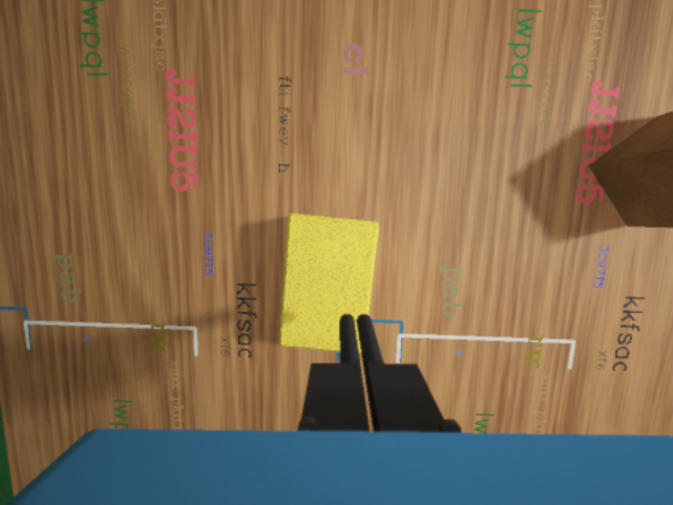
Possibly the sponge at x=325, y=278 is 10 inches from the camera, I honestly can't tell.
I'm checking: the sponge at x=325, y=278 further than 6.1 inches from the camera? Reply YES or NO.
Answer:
YES.
